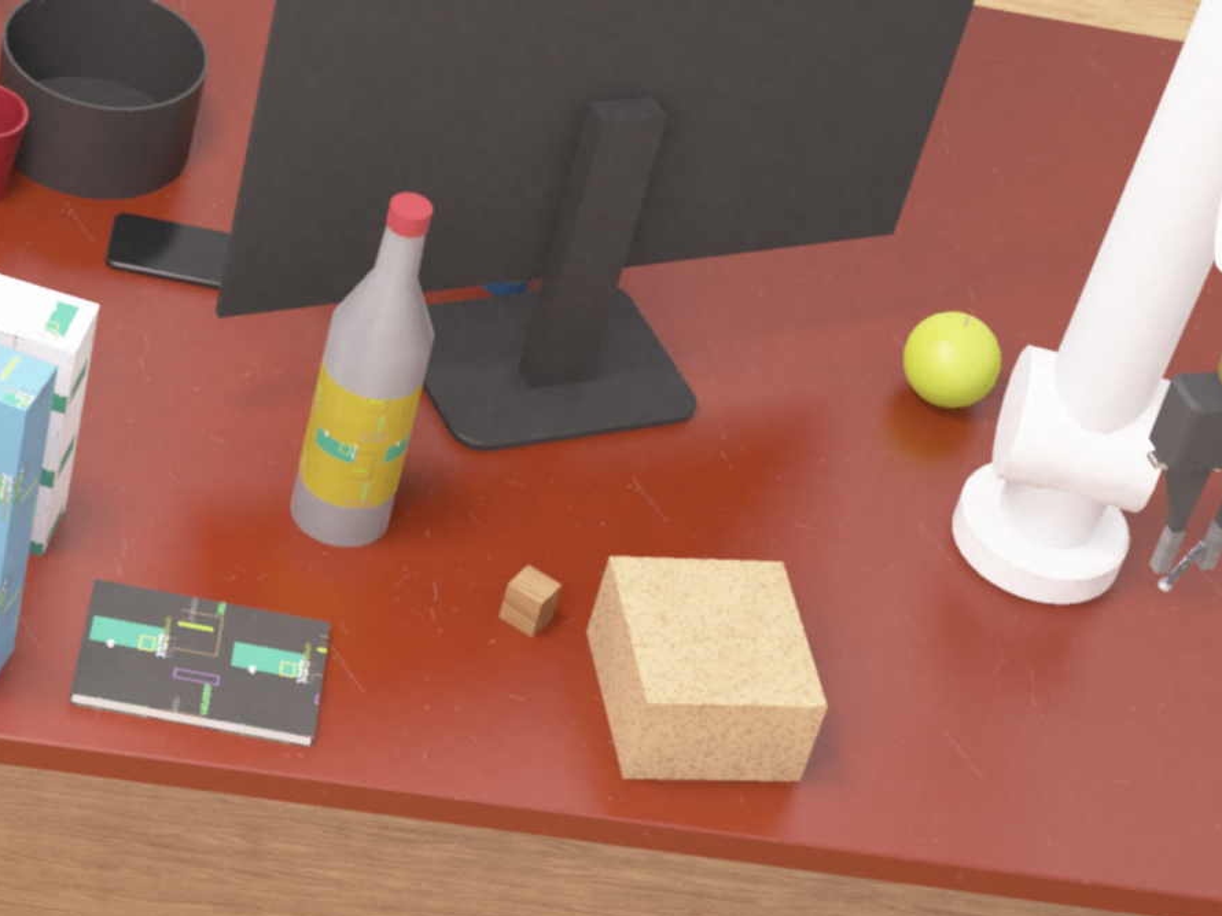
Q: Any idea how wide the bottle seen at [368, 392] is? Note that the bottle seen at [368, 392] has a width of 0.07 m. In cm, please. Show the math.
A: Physical span = 7.0 cm, as given
There's nothing to calculate: the width is 7.0 cm.
